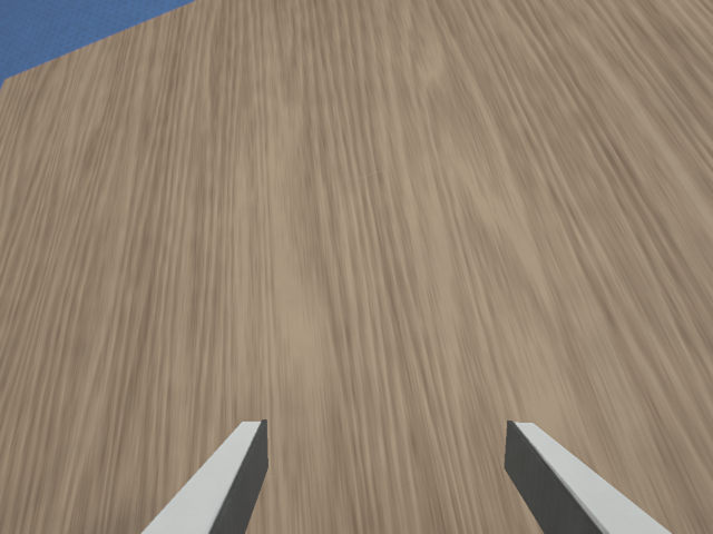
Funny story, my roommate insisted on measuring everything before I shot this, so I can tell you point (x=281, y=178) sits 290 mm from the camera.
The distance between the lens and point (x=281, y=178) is 290 mm.
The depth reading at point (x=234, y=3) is 412 mm.
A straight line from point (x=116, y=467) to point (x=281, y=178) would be 242 mm long.
